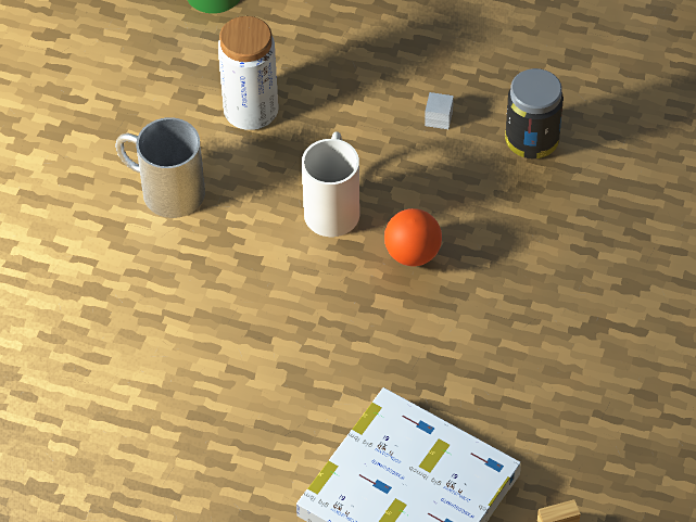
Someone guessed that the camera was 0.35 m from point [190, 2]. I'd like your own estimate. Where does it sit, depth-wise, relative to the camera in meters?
3.15
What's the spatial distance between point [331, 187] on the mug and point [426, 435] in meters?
0.33
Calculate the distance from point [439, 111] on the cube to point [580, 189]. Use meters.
0.2
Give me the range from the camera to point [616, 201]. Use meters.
2.96
